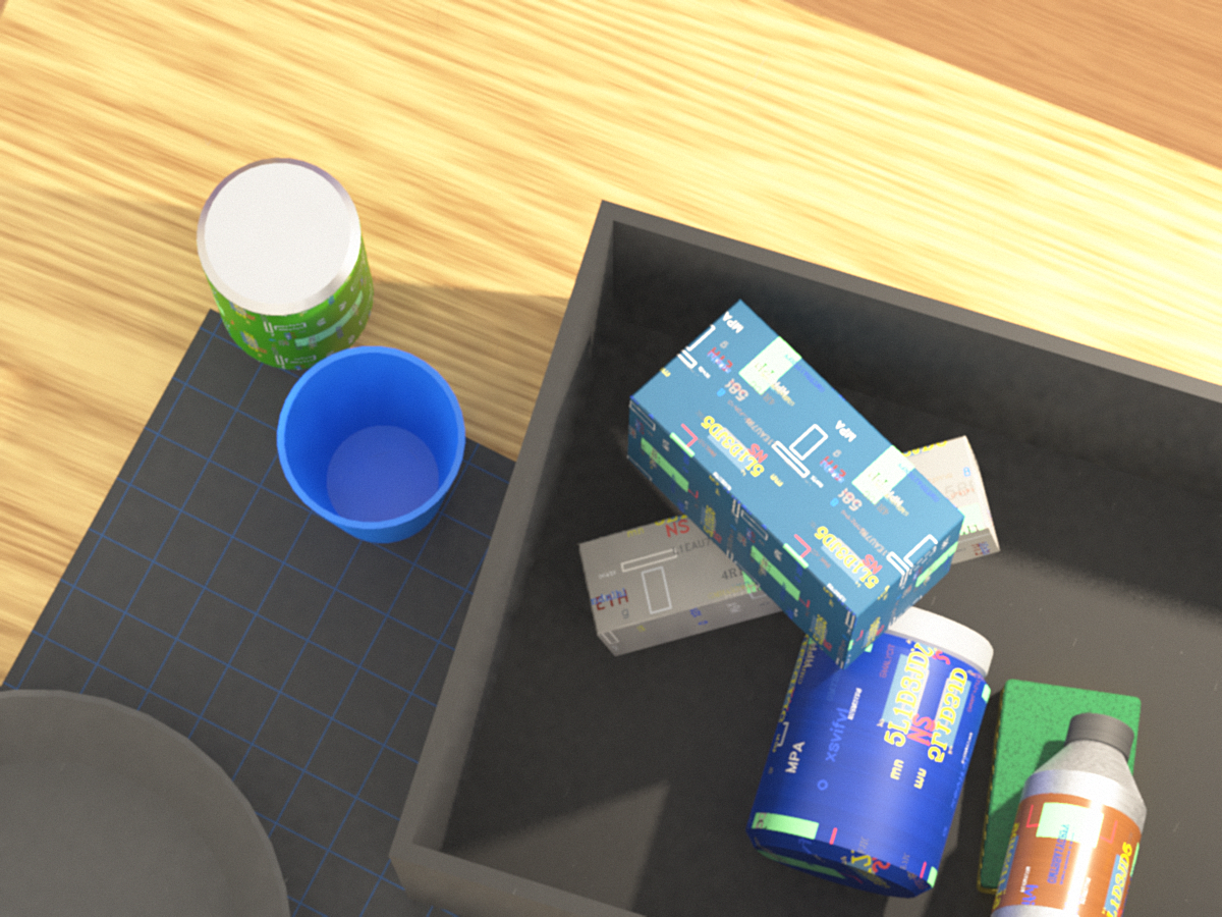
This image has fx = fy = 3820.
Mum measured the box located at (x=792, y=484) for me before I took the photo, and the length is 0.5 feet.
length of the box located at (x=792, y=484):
0.5 feet.
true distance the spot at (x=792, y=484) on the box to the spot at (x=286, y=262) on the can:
0.8 feet.
